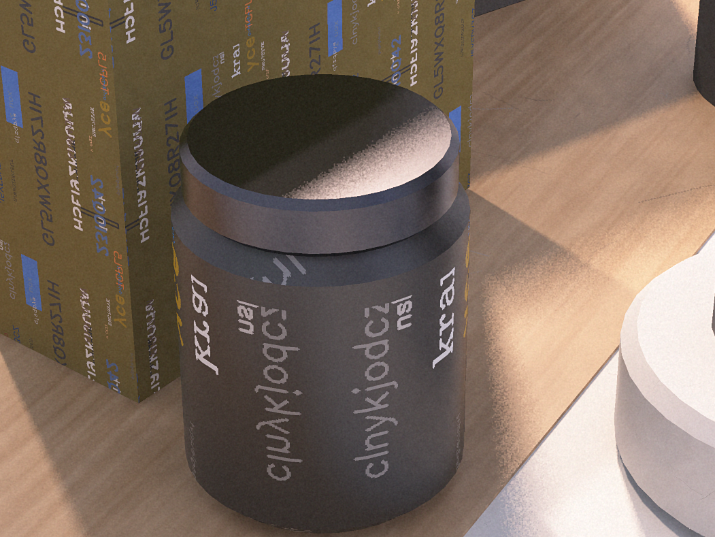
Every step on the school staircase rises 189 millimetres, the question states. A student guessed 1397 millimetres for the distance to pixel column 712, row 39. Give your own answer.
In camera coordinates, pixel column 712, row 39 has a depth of 696 millimetres.
